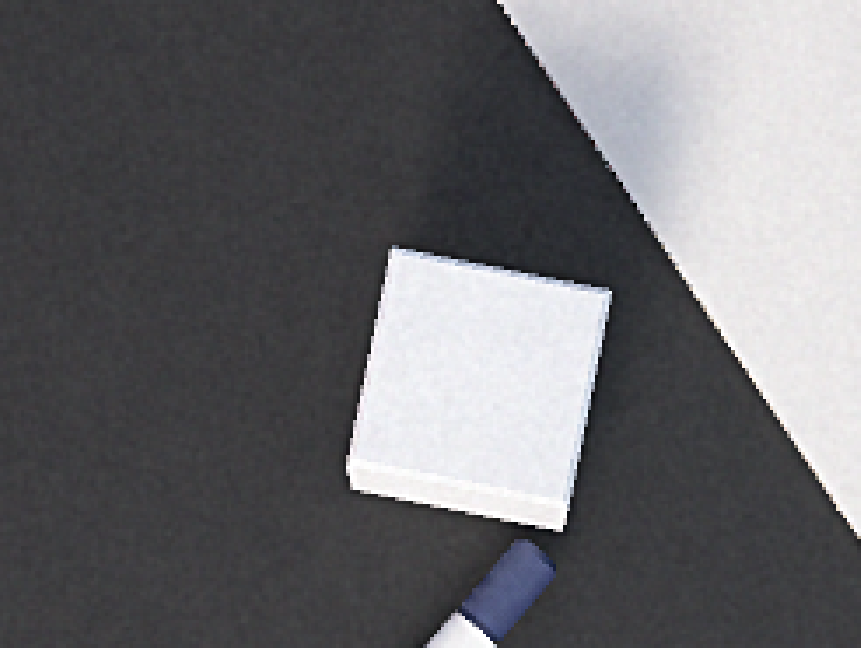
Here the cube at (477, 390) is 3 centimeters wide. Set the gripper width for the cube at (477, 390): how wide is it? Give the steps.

Actual span = 3.0 cm (as stated)
So the width is 3.0 cm.
